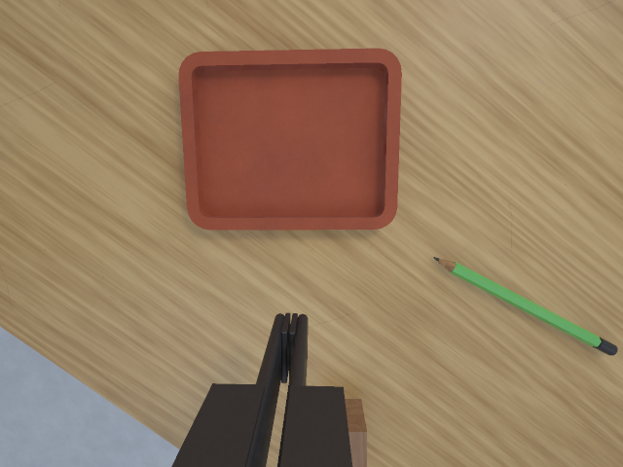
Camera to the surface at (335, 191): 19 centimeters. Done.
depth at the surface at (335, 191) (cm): 19
